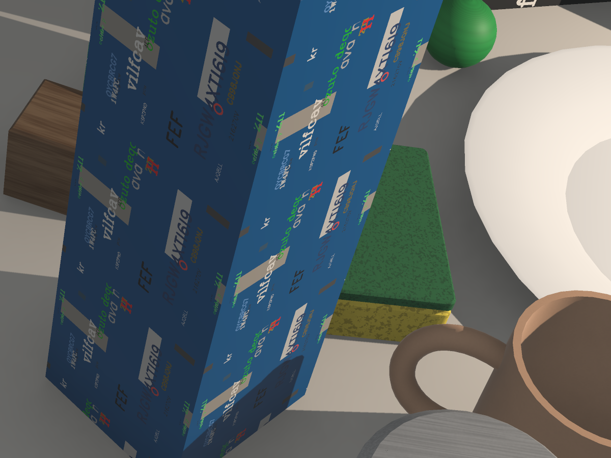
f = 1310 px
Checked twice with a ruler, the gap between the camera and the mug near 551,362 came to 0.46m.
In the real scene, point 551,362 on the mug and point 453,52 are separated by 0.206m, point to point.
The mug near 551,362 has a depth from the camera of 0.46m.
